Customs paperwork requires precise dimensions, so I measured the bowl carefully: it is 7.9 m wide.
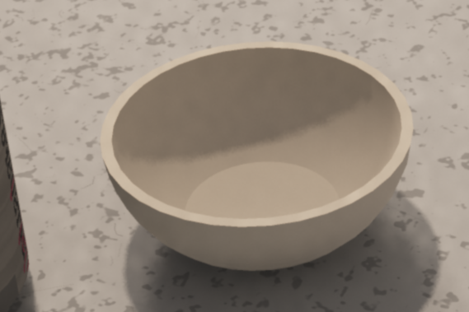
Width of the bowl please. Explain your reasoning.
7.9 m can't be right, so I'll go by the picture.
Distance ~ 41.9 cm
Edge pixels: (109, 176), (412, 135)
Size in the image = sqrt((412 - 109)**2 + (176 - 135)**2) = 306 px
Focal length ~ 1630 px
Real size = distance * size in the image / focal length = 41.9 * 306 / 1630 = 7.9 cm
